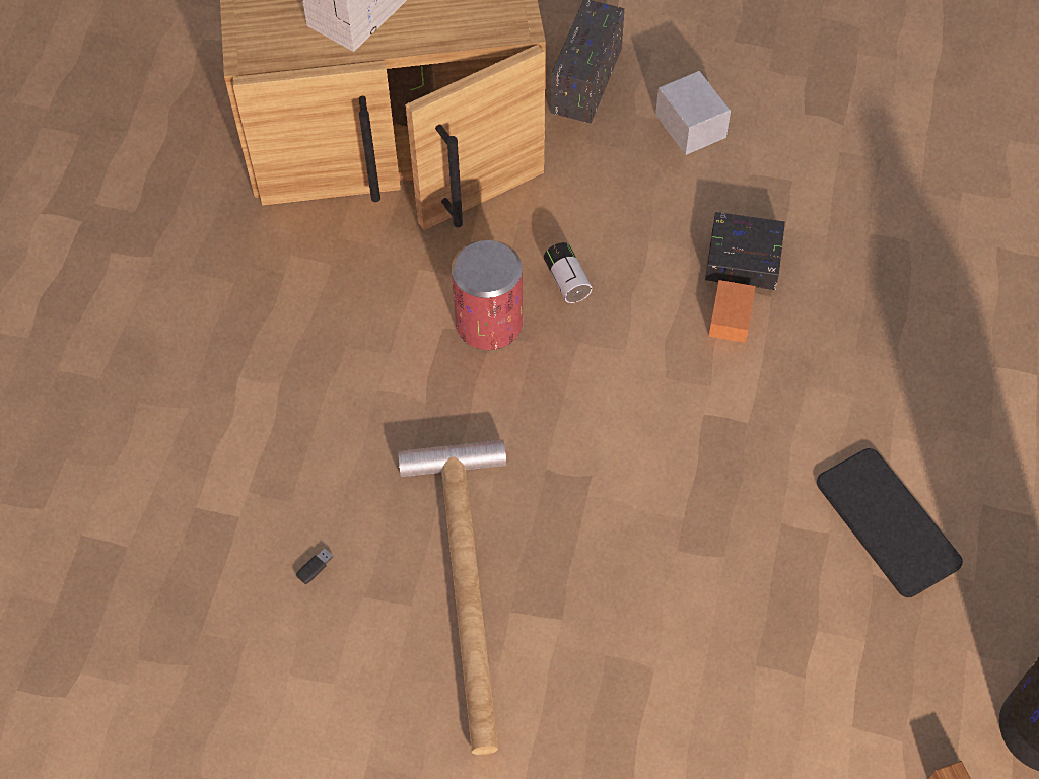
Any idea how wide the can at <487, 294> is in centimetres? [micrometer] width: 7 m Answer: I think there's been a mix-up: it looks like 7 cm, not 7 m.
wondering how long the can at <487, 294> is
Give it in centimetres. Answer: 12 cm
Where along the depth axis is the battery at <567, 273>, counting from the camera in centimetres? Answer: 170 cm
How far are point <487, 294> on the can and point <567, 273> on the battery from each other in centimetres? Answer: 14 cm
